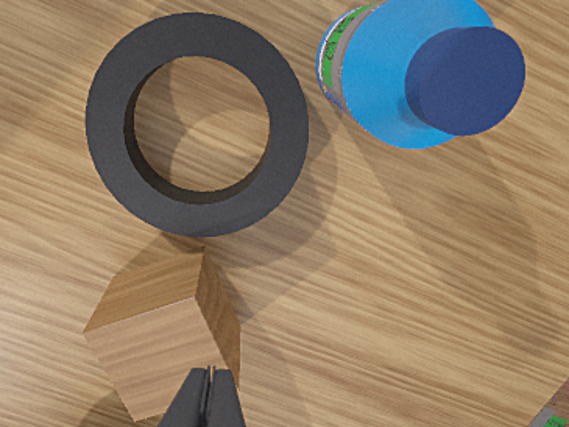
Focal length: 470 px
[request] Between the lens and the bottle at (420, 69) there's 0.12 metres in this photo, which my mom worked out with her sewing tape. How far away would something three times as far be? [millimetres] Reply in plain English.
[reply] That comes to 360 mm.
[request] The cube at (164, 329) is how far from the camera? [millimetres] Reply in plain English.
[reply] In camera coordinates, the cube at (164, 329) has a depth of 201 mm.
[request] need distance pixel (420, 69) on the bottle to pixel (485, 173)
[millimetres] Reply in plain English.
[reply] The segment joining pixel (420, 69) on the bottle and pixel (485, 173) has a length of 143 mm.
